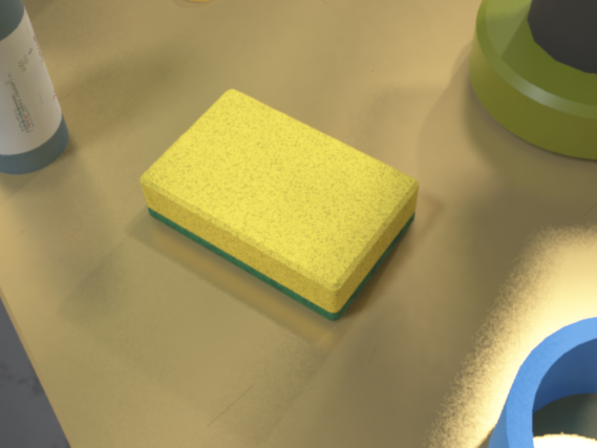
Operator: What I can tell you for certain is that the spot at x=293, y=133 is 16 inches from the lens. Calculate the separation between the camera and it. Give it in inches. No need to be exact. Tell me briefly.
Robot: Measured from the camera, the spot at x=293, y=133 is 16 inches away.
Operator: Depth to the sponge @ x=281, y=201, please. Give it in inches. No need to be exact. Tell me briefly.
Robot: The z-distance from the camera to the sponge @ x=281, y=201 is 15 inches.
